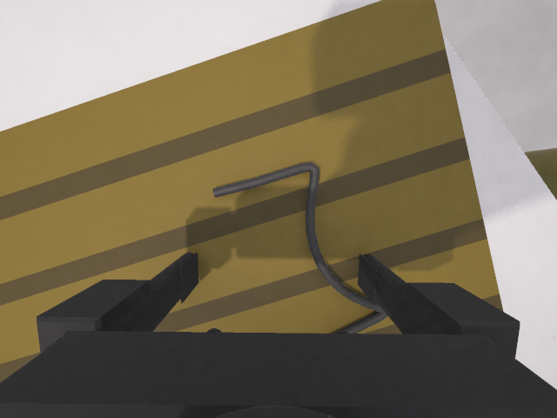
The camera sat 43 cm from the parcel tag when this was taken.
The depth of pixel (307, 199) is 13.5 cm.
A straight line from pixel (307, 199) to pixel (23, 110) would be 18 cm long.
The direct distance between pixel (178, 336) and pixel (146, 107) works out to 13.2 cm.
